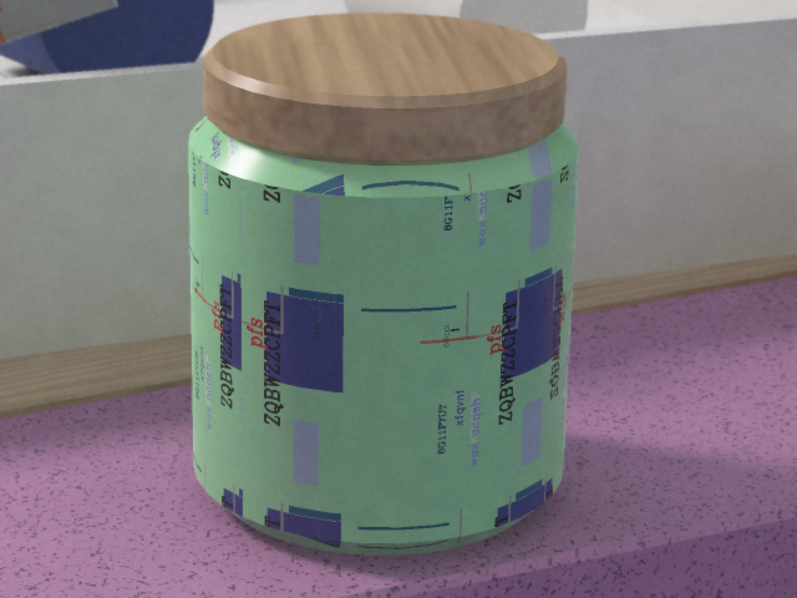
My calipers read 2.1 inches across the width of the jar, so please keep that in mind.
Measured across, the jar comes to 2.1 inches.
